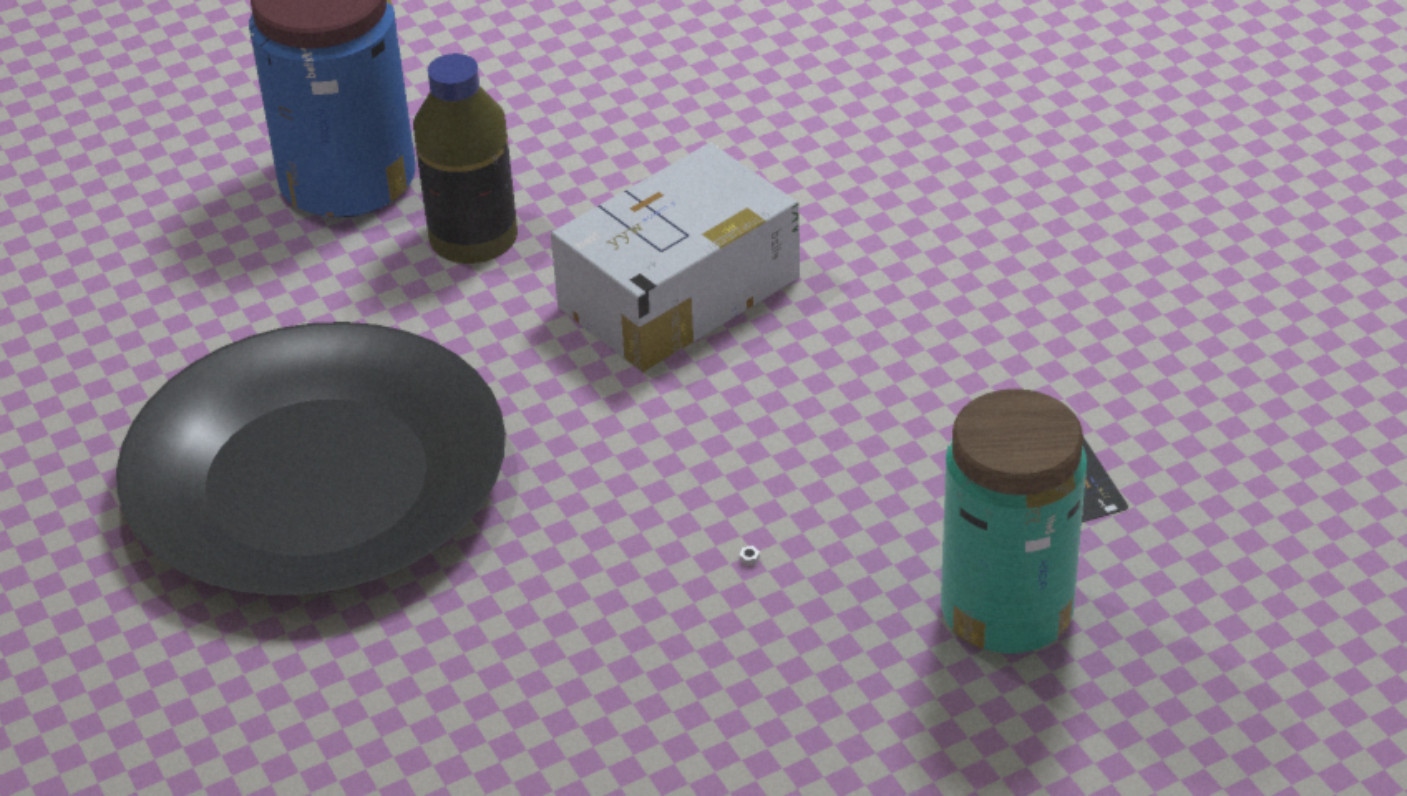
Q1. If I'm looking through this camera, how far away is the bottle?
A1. About 5.3 ft from the camera.

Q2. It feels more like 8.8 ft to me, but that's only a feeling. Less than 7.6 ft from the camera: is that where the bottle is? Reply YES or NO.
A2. YES.

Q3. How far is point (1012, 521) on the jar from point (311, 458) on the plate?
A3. Estimated: 1.4 ft.

